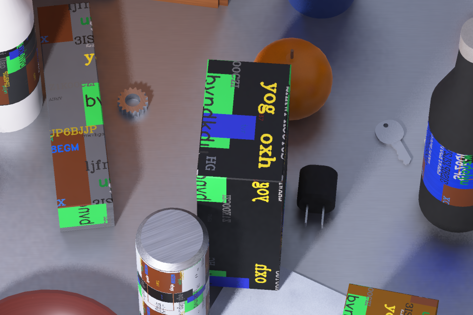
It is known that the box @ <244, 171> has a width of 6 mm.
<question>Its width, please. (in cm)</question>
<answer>6 mm can't be right. It looks like about 6 centimeters.</answer>
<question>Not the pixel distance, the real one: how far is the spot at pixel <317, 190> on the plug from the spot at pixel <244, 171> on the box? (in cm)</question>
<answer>16 centimeters.</answer>
